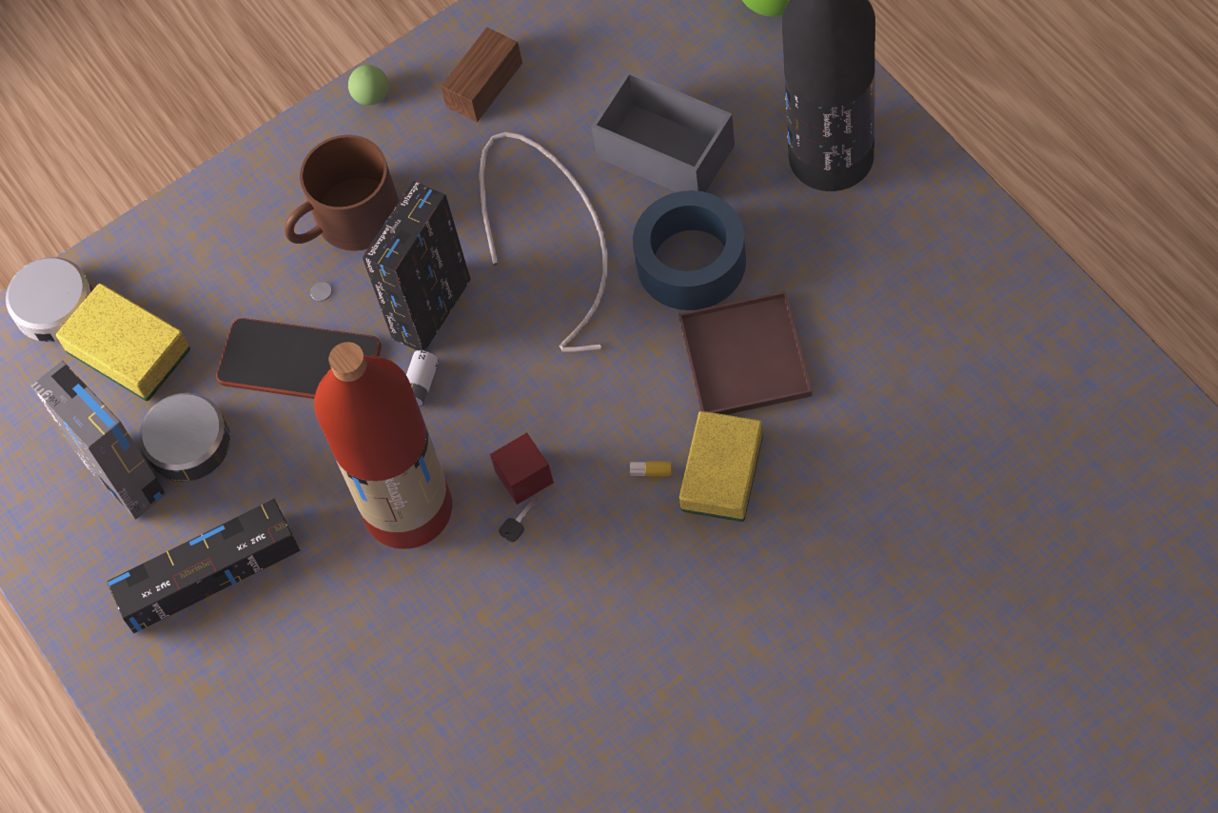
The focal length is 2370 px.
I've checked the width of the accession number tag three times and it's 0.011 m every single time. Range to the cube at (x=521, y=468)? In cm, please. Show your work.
True span: about 4.6 cm
Edges: (501, 480), (542, 456)
Span in the image = sqrt((542 - 501)^2 + (480 - 456)^2) = 48 px
Depth = focal length * true span / span in the image = 2370 * 4.6 / 48 = 227.1 cm
